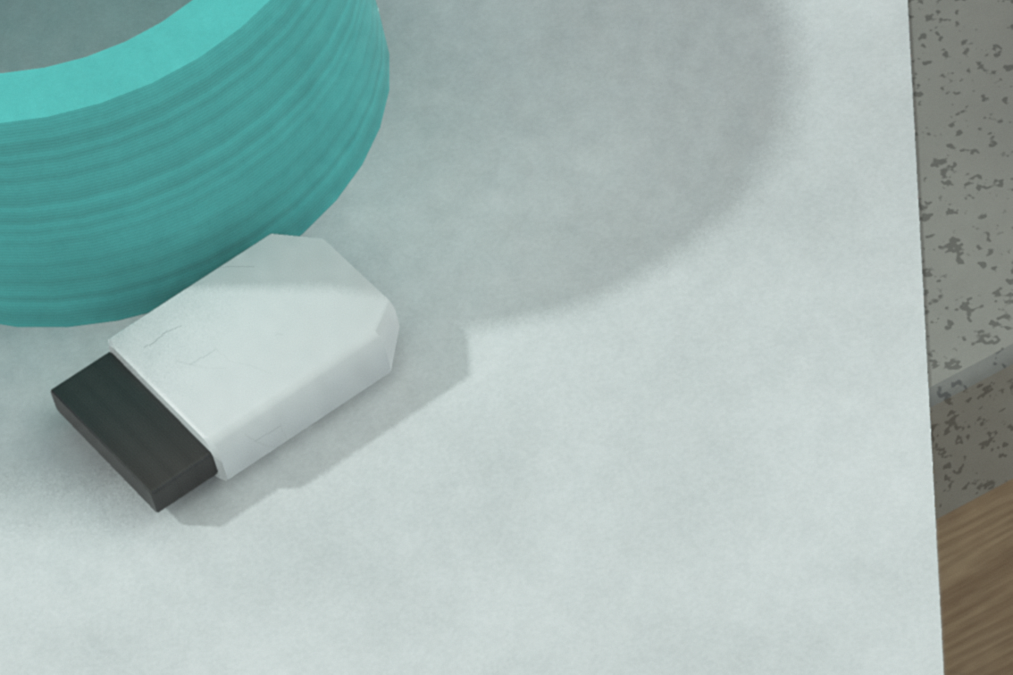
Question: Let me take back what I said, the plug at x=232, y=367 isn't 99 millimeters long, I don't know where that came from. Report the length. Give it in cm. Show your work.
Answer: Distance ≈ 80.5 cm
Opposite edges: (100, 454), (365, 278)
Span in the image = √((365 - 100)² + (454 - 278)²) = 318 px
Focal length ≈ 5100 px
Real span = distance × span in the image / focal length = 80.5 × 318 / 5100 = 5.0 cm
